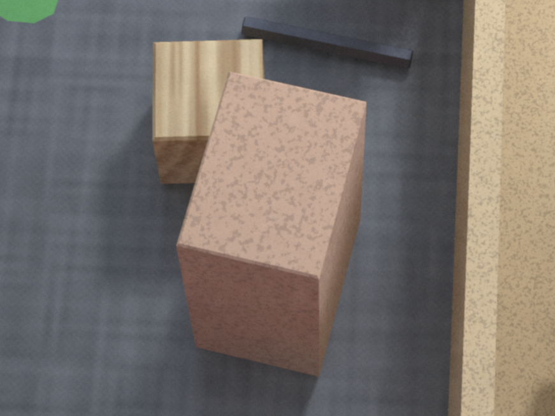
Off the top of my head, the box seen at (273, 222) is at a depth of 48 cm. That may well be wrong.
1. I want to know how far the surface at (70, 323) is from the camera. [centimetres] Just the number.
67
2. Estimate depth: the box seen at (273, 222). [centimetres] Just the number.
57.7
